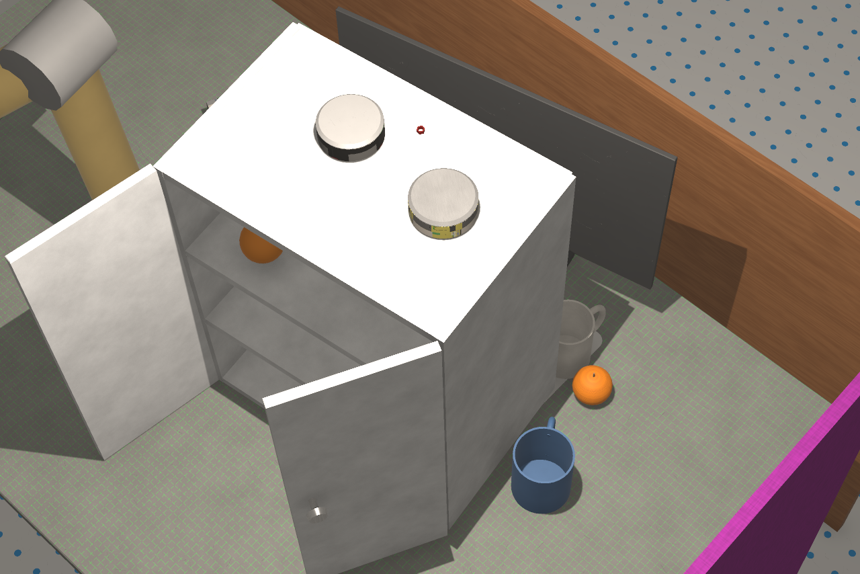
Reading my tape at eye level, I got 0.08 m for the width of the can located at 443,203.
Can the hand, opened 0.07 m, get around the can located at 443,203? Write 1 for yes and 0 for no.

0

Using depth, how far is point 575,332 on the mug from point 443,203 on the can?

0.6 m.

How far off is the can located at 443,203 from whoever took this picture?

1.75 m.

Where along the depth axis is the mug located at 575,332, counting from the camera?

2.29 m.

